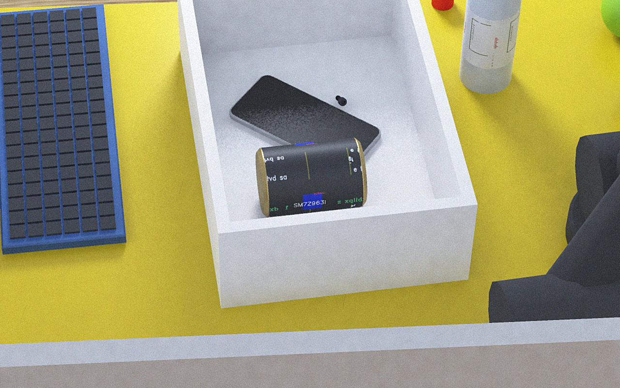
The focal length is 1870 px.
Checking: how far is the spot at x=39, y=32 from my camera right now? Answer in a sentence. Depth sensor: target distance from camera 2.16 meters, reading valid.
Measured from the camera, the spot at x=39, y=32 is 2.16 meters away.
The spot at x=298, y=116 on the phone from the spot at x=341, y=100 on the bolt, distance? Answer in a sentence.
As the crow flies, the spot at x=298, y=116 on the phone to the spot at x=341, y=100 on the bolt is 0.05 meters.
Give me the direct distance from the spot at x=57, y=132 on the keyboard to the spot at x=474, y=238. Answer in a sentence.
Going straight from the spot at x=57, y=132 on the keyboard to the spot at x=474, y=238 covers 0.47 meters.
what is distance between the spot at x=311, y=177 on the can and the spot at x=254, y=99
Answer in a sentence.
The spot at x=311, y=177 on the can and the spot at x=254, y=99 are 0.19 meters apart.
